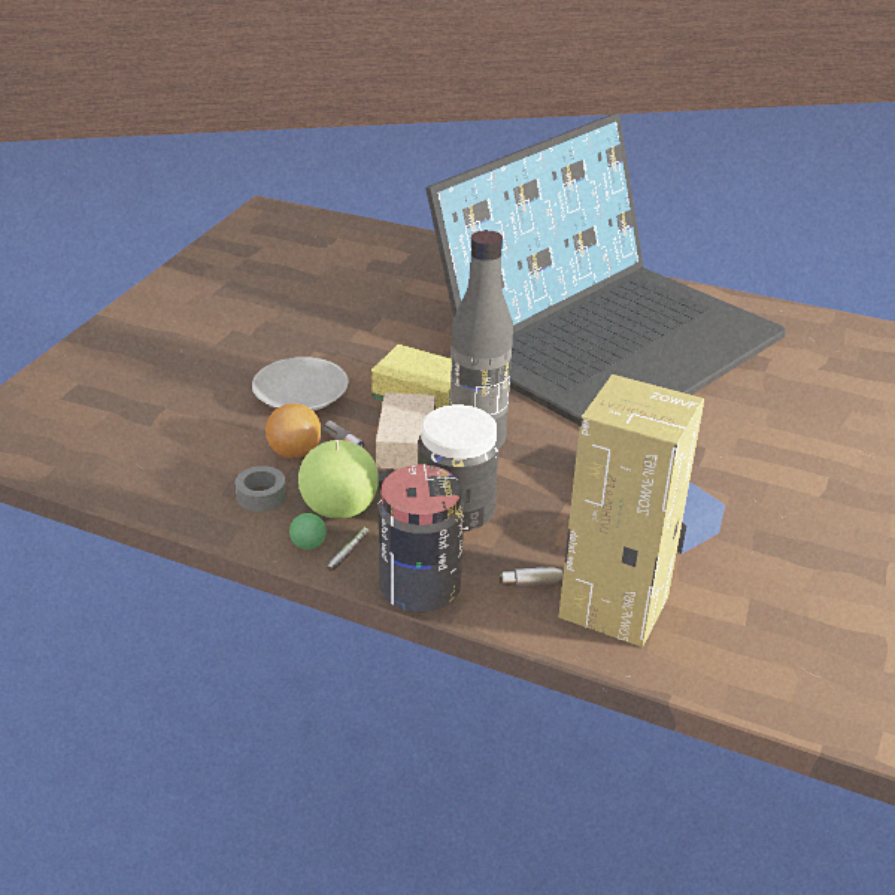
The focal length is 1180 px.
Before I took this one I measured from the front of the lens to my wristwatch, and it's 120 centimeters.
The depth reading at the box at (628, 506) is 92.3 centimeters.
